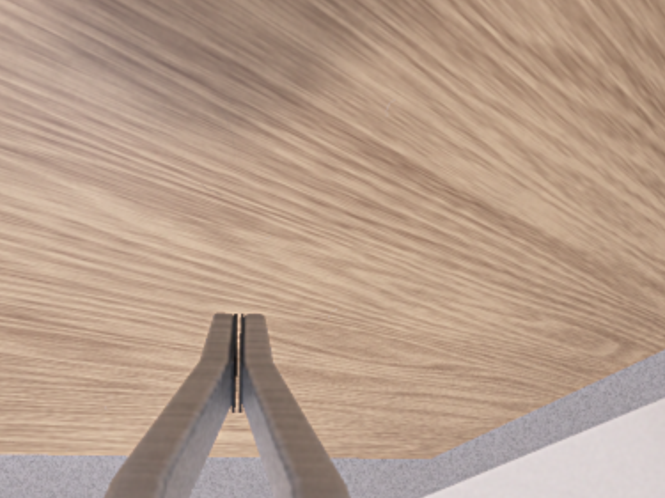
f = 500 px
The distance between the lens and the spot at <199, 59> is 16.1cm.
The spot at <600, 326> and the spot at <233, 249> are 36.1cm apart.
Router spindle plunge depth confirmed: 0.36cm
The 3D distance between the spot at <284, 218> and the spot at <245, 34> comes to 9.1cm.
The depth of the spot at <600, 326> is 46.7cm.
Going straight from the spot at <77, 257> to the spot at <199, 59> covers 10.8cm.
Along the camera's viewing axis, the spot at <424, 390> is 47.8cm out.
